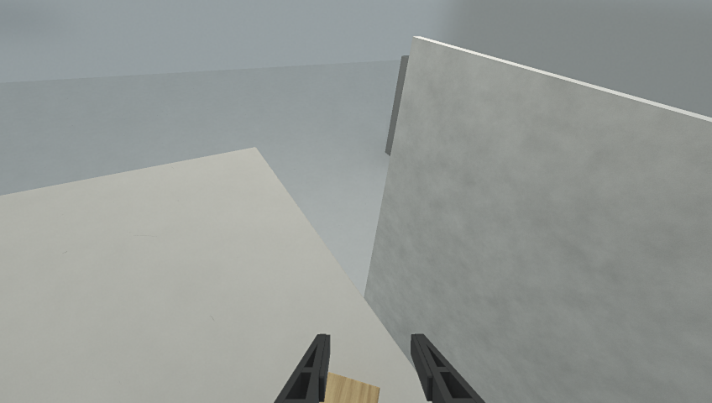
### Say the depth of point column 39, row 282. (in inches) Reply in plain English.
Looks like 10.3in.

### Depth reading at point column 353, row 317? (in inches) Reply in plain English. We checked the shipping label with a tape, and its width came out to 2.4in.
I'd say 10.3in.

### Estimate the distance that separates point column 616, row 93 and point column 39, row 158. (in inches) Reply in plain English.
118.7in or so.

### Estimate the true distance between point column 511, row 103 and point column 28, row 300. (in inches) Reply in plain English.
roughly 24.4in

